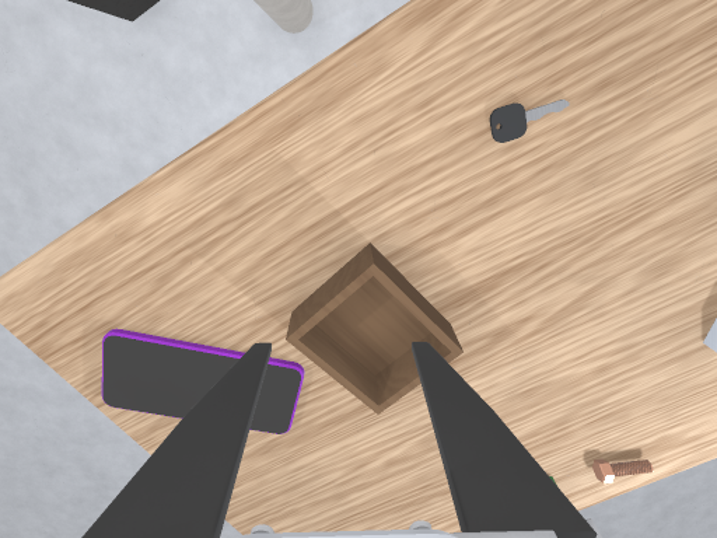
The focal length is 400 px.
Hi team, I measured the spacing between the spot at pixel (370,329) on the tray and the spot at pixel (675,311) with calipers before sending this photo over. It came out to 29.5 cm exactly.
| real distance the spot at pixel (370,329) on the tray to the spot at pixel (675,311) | 29.5 cm. |
